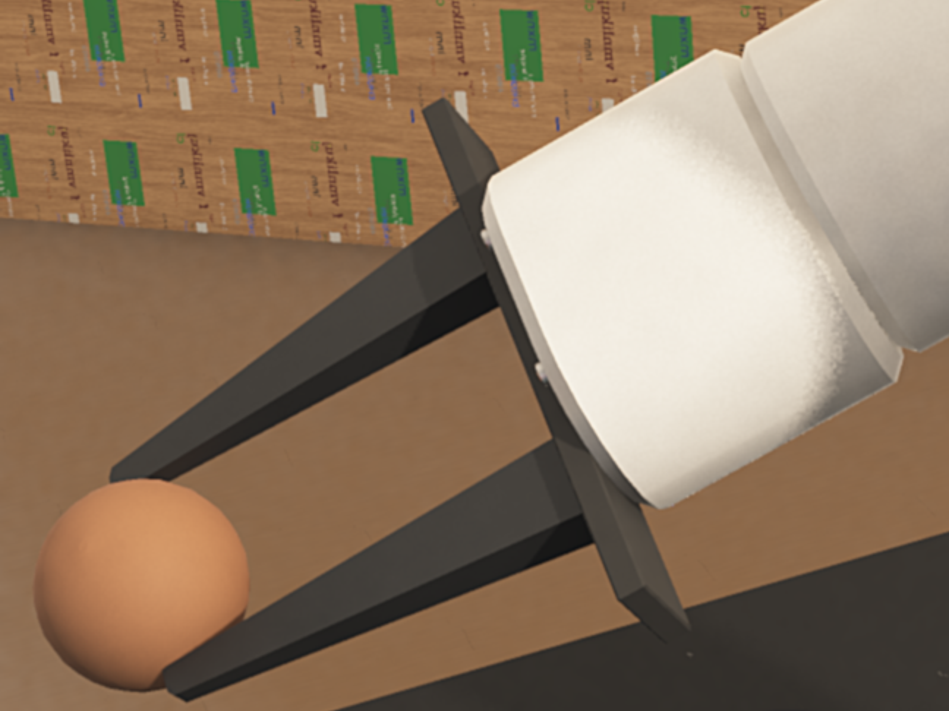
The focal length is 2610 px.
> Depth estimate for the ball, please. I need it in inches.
The camera sees the ball at a depth of 20 inches.
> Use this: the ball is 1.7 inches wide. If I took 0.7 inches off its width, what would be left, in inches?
That comes to 1 inch.
